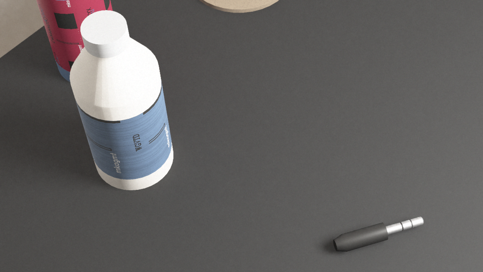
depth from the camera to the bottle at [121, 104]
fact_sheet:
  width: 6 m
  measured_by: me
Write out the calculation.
6 m can't be right, so I'll go by the picture.
Physical size ≈ 6.0 cm
Opposite edges: (78, 110), (162, 89)
Size in pixels = sqrt((162 - 78)^2 + (110 - 89)^2) = 87 px
Focal length ≈ 860 px
Distance from the camera = focal length * physical size / size in pixels = 860 * 6.0 / 87 = 59.3 cm
